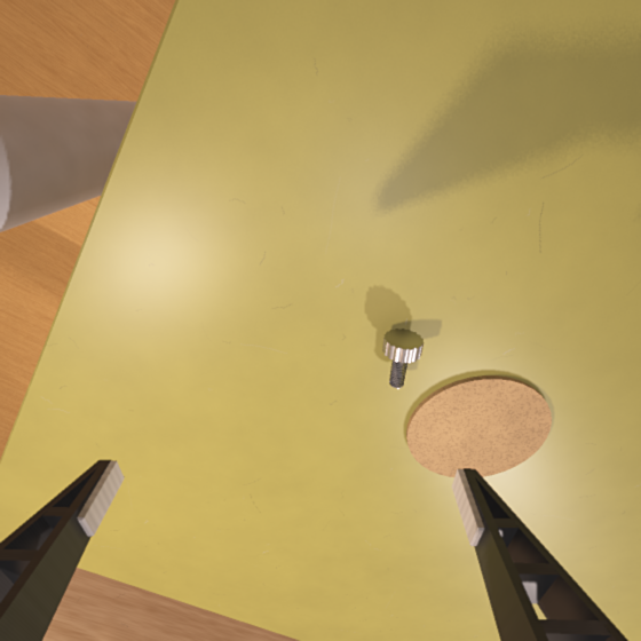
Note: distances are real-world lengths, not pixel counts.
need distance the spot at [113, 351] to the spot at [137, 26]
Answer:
Around 79 centimetres, point to point.
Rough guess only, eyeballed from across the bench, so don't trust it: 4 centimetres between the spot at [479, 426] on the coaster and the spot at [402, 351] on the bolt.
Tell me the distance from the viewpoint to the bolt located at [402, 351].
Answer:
Depth: 21 centimetres.
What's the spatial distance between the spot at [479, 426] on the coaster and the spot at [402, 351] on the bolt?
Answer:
roughly 11 centimetres
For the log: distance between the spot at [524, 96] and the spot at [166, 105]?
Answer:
17 centimetres
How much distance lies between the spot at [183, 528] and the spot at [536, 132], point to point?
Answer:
That's roughly 41 centimetres.
